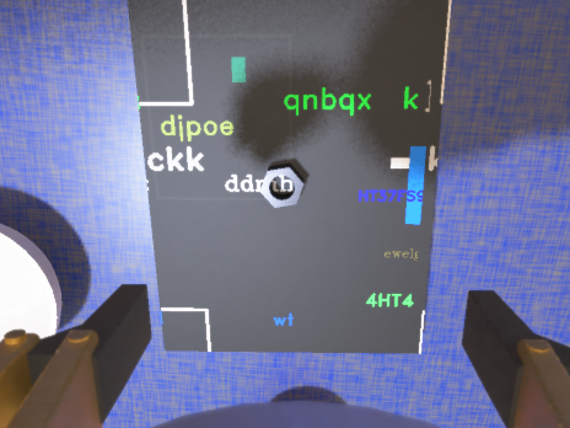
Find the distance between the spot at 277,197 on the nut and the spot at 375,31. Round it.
About 9 cm, straight-line.
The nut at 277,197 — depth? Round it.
The camera is 25 cm from the nut at 277,197.
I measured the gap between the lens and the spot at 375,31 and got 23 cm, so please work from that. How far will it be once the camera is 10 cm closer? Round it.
That would be 13 cm.
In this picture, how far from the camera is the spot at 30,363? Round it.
That's 11 cm.
